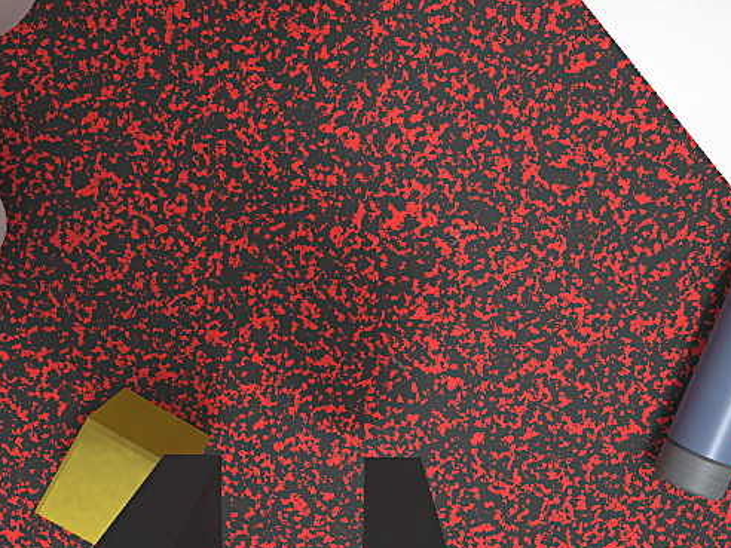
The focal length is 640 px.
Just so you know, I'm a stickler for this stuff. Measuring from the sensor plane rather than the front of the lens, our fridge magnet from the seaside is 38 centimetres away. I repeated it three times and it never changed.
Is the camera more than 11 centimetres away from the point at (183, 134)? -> Yes.
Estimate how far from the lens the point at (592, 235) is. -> 17 centimetres.
